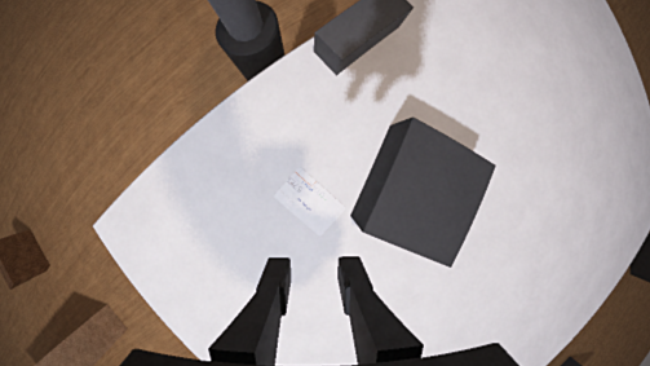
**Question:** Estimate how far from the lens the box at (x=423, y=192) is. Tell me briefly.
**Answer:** It's 309 millimeters away.

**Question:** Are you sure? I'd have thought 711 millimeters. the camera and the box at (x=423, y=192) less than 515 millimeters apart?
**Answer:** yep

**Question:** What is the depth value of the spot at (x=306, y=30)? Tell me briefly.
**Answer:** About 1053 millimeters from the camera.

